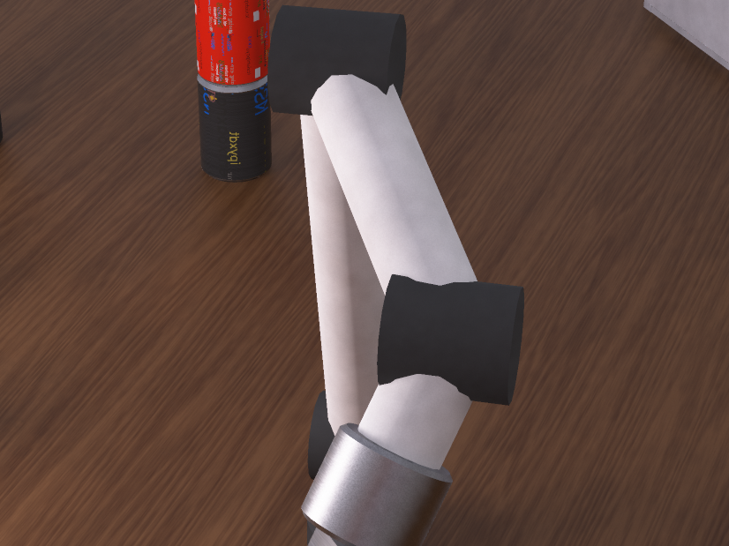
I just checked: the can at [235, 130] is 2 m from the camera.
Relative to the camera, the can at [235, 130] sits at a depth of 2 m.
